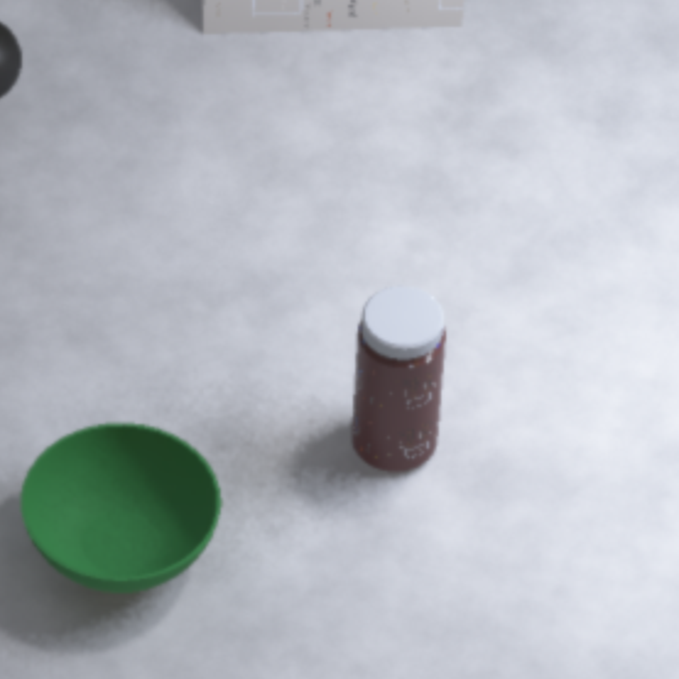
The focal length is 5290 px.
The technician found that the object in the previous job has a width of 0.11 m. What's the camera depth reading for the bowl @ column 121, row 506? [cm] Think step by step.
Physical span ≈ 13.6 cm
Endpoints: (23, 507), (219, 507)
Apparent span = 219 − 23 = 196 px
Depth = focal length × physical span / apparent span = 5290 × 13.6 / 196 = 367.1 cm
